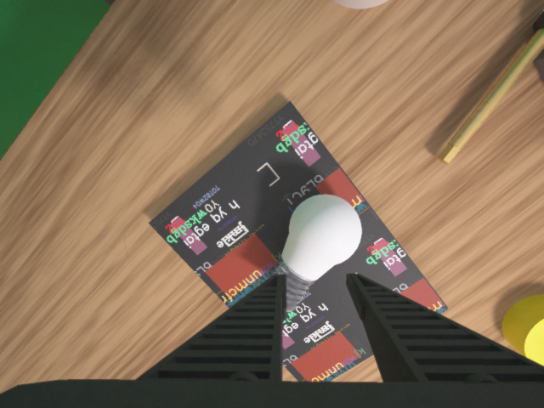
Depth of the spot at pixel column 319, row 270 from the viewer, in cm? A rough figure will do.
16

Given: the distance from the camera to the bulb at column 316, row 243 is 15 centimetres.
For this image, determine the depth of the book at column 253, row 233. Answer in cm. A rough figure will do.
19

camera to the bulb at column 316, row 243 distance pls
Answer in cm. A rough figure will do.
15

